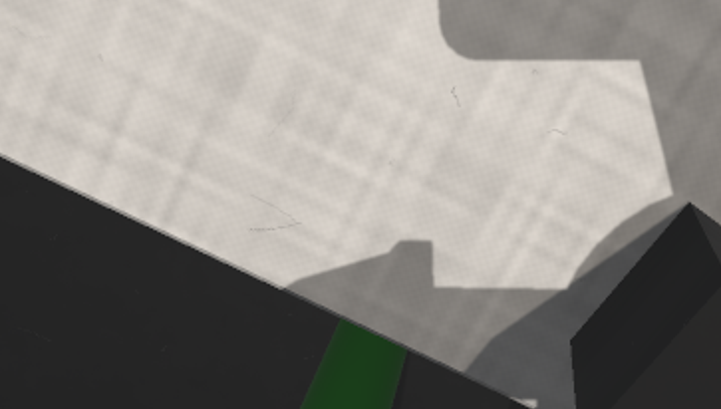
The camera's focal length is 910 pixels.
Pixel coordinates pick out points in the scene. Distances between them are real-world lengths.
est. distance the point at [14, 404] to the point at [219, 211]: 1224 mm
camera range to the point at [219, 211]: 238 mm
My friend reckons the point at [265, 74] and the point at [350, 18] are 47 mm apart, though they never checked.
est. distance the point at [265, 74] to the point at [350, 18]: 25 mm
